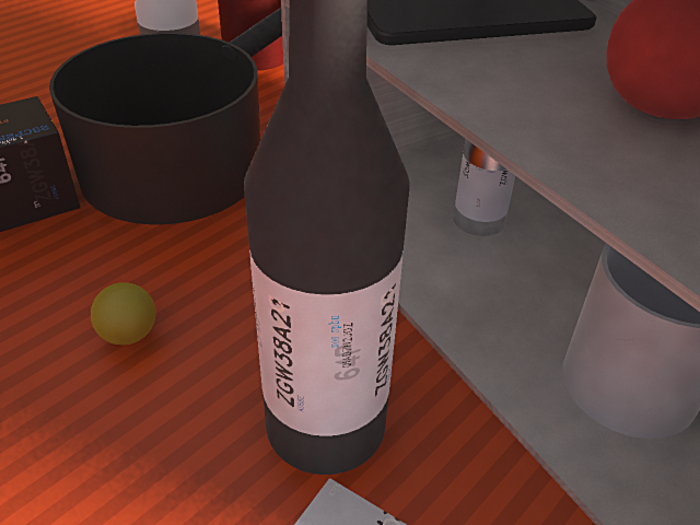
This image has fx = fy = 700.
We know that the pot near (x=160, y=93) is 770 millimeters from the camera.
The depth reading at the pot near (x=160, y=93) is 770 millimeters.
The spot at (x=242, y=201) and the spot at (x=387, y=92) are 181 millimeters apart.
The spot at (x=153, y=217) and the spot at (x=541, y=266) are 361 millimeters apart.
